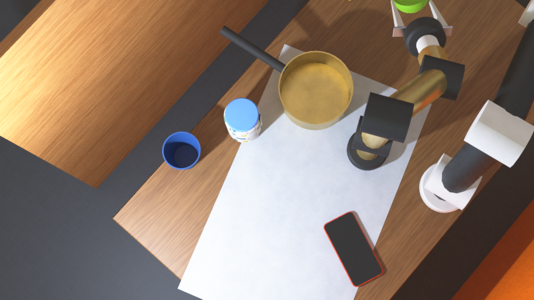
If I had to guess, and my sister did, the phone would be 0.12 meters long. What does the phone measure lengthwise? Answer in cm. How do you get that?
Depth ≈ 220.8 cm
Endpoints: (336, 218), (369, 280)
Span in pixels = √((369 − 336)² + (280 − 218)²) = 70 px
Focal length ≈ 970 px
Physical span = depth × span in pixels / focal length = 220.8 × 70 / 970 = 15.9 cm
